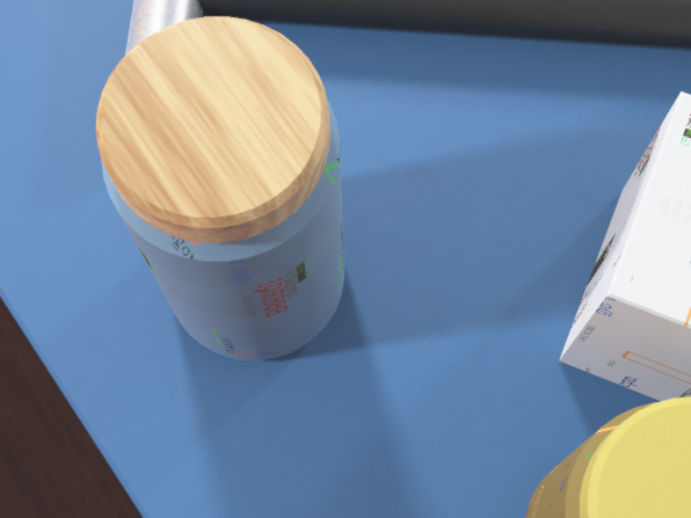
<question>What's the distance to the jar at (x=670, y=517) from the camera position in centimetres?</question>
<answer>27.7</answer>
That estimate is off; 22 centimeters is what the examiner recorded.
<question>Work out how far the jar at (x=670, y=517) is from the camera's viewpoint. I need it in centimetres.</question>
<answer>22</answer>
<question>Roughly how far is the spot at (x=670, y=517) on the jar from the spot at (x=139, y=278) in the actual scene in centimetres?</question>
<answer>16.8</answer>
